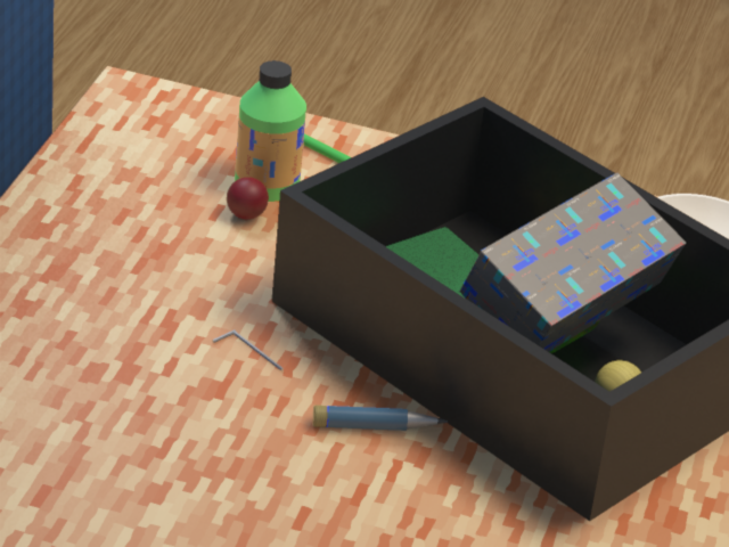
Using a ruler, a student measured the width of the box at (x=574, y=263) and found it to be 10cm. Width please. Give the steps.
Physical size = 10.0 cm (as stated)
There's nothing to calculate: the width is 10.0 cm.
